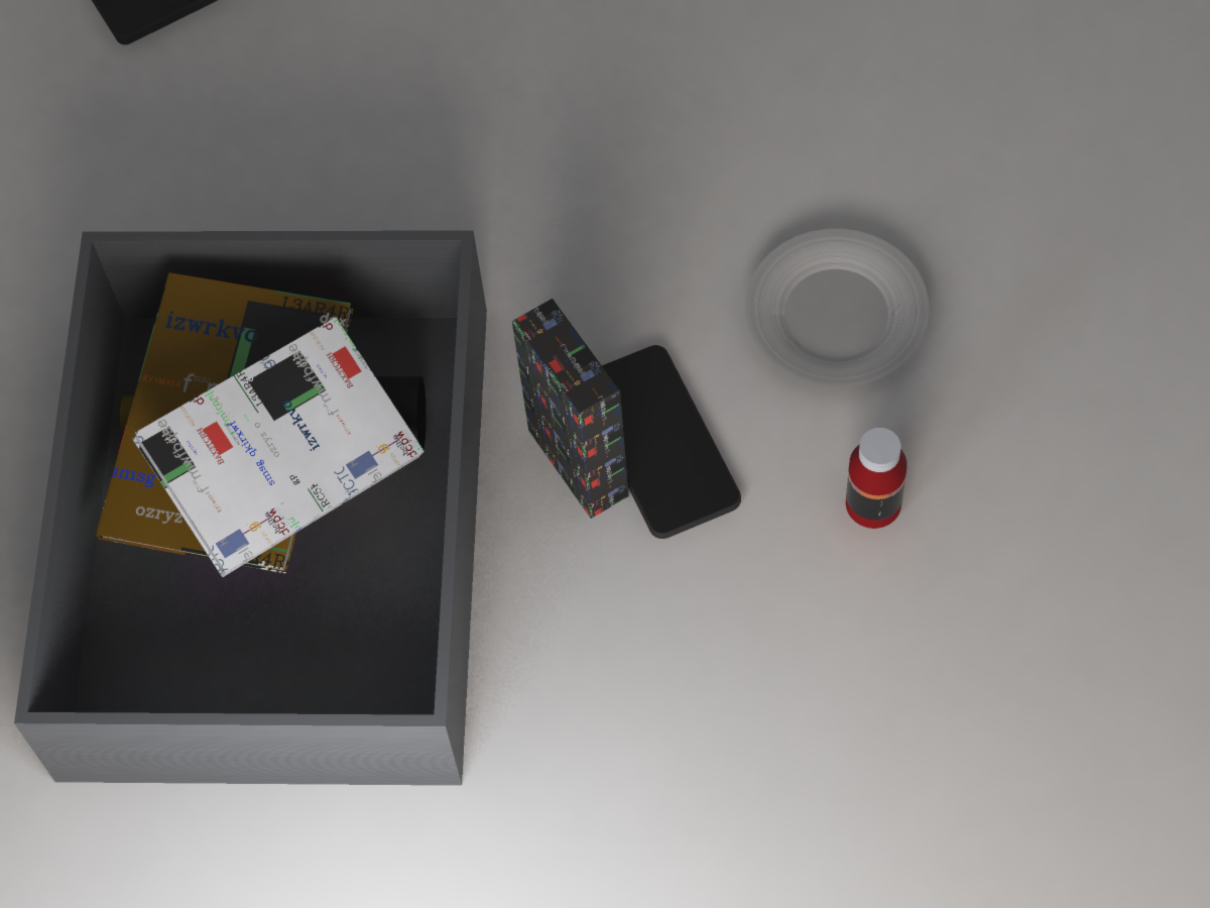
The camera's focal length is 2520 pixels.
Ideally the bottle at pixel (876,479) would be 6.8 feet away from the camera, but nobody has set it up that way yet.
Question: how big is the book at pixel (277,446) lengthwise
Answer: around 0.6 feet

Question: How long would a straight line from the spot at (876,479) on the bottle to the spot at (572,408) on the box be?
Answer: About 0.8 feet.

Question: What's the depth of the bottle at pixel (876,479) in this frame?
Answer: It's about 6.1 feet away.

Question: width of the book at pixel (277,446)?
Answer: Around 0.4 feet, I'd say.

